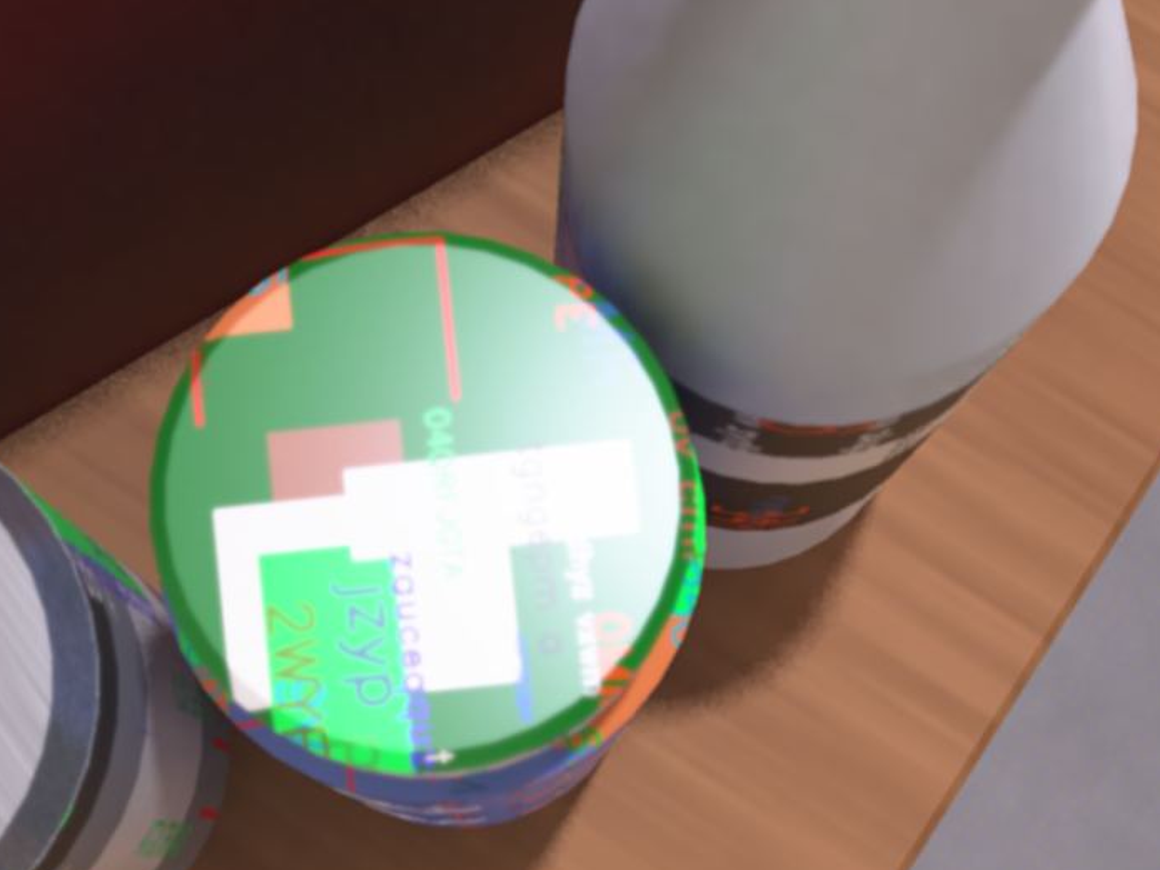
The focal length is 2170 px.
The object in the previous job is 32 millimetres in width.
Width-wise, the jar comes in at 60 millimetres.
